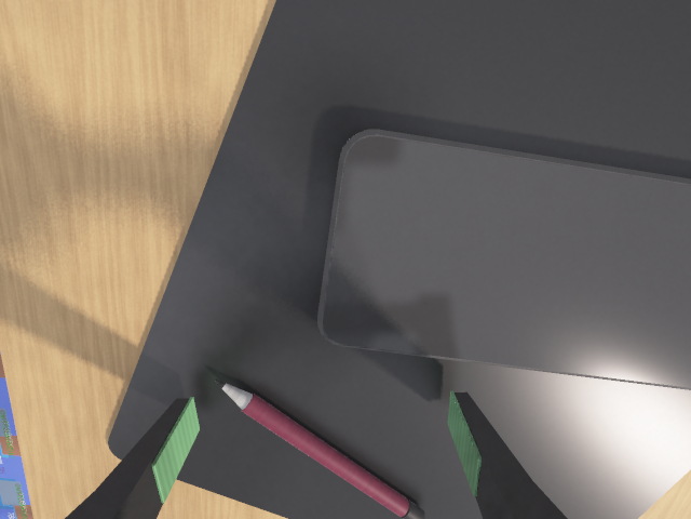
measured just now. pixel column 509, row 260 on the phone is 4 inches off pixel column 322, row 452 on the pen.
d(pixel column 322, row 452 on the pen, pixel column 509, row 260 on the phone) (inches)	4
